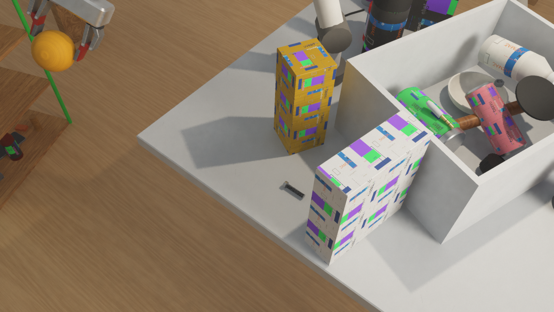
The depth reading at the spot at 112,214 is 70.9 inches.
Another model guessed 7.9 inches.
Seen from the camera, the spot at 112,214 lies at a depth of 70.9 inches.
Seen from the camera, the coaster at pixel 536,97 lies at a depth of 31.8 inches.
